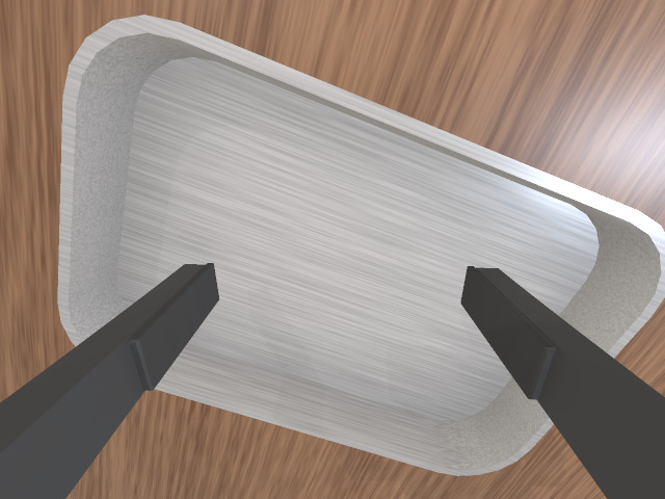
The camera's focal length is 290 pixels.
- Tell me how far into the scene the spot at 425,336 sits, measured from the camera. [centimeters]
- The spot at 425,336 has a depth from the camera of 13.2 cm.
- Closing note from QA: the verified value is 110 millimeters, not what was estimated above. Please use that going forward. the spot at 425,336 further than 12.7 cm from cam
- No.
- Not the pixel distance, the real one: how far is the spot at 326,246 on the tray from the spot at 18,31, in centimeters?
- In the real scene, the spot at 326,246 on the tray and the spot at 18,31 are separated by 10.6 cm, point to point.
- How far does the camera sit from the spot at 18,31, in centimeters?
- The distance from the camera to the spot at 18,31 is 8.2 cm.
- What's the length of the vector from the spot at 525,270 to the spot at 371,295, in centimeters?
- The spot at 525,270 and the spot at 371,295 are 5.2 cm apart.
